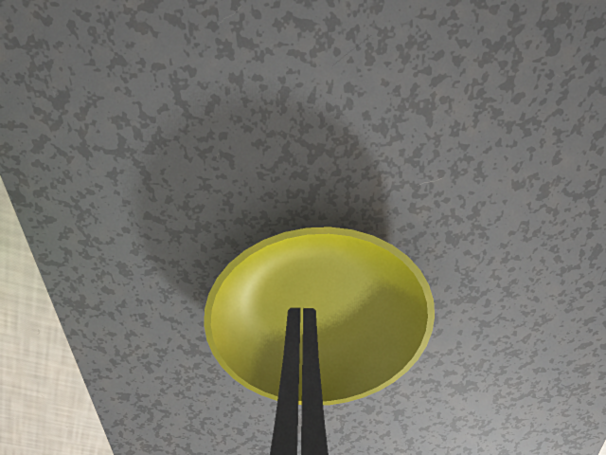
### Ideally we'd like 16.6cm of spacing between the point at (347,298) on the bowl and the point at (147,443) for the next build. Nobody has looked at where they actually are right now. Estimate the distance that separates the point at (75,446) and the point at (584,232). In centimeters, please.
30.3cm

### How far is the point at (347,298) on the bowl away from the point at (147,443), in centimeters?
16cm

